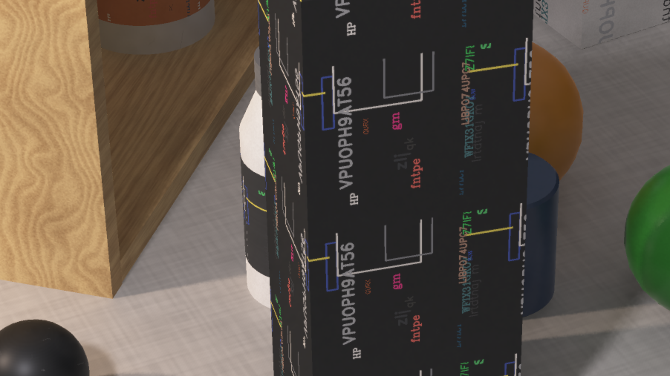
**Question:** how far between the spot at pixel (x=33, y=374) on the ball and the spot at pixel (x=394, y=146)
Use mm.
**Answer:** 167

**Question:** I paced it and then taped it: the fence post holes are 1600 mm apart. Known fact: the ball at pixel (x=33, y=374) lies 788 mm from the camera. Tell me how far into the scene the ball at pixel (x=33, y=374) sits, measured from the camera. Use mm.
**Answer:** 788

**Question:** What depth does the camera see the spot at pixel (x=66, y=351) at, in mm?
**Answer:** 796

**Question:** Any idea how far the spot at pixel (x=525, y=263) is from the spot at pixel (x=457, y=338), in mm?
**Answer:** 96

